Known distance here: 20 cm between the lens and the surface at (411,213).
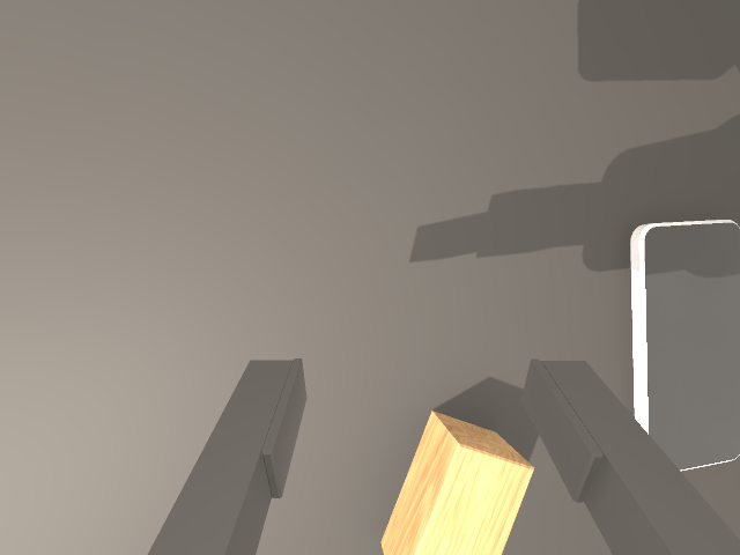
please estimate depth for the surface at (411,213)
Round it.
20 cm.
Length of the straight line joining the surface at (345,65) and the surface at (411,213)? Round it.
9 cm.
